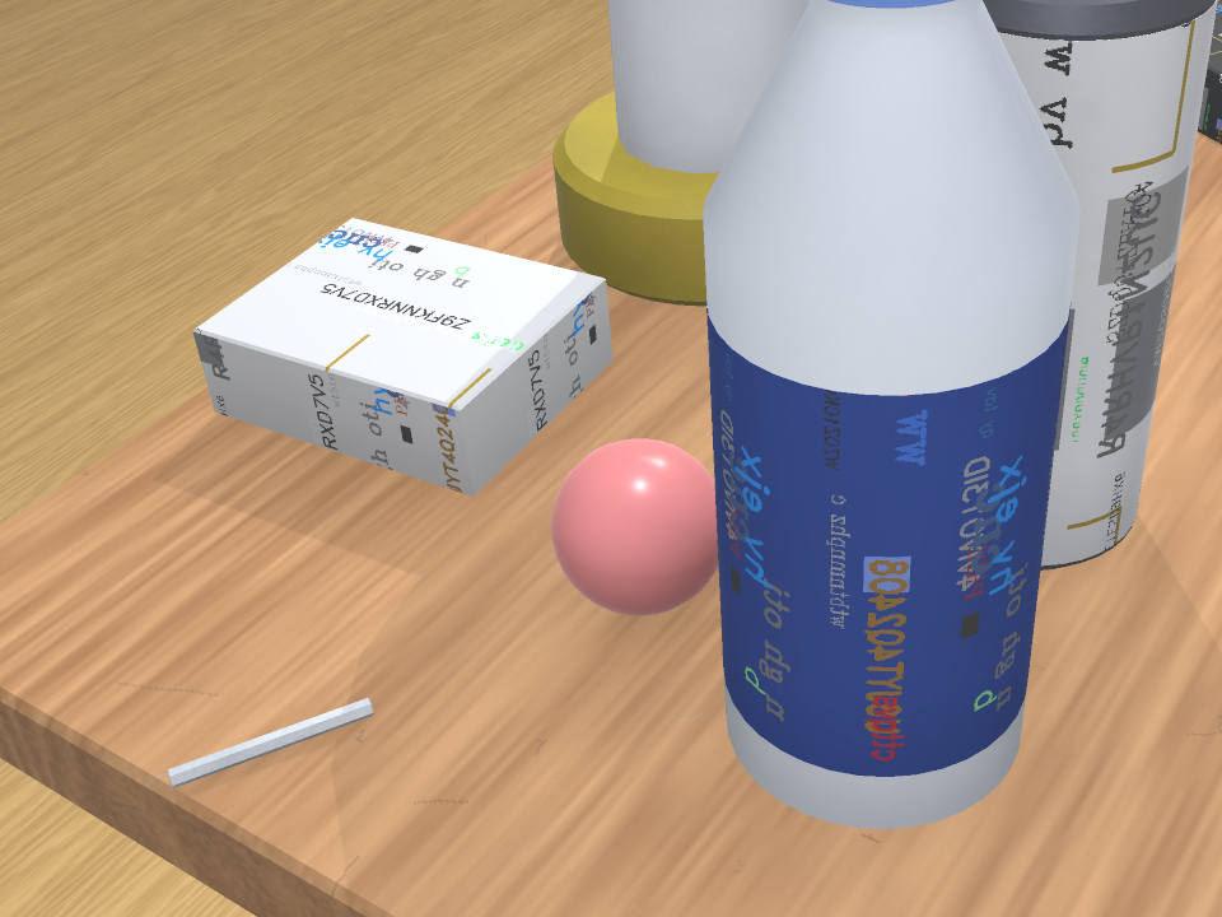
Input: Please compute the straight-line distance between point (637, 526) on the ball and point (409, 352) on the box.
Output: That's roughly 0.1 m.
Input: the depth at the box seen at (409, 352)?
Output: Looks like 0.4 m.
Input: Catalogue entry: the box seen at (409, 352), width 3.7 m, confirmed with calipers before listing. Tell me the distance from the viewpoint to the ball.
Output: Roughly 0.33 m.
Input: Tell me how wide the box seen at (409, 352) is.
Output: Roughly 0.1 m. The 3.7 m figure must have the wrong number or unit.
